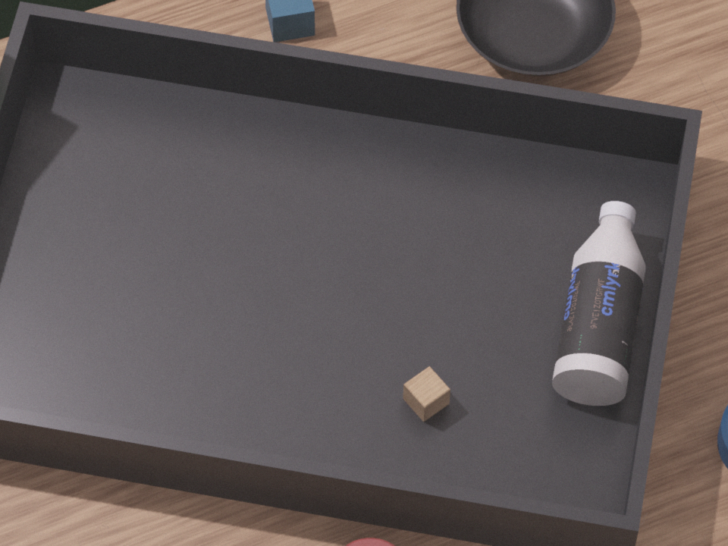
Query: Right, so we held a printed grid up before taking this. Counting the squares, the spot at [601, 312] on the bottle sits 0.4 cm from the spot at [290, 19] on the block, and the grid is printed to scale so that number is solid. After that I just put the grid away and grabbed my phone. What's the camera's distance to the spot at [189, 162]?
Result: Roughly 2.4 m from the viewpoint.
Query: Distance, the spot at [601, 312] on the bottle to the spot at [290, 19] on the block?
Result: Roughly 0.4 m. The 0.4 cm figure must have the wrong number or unit.
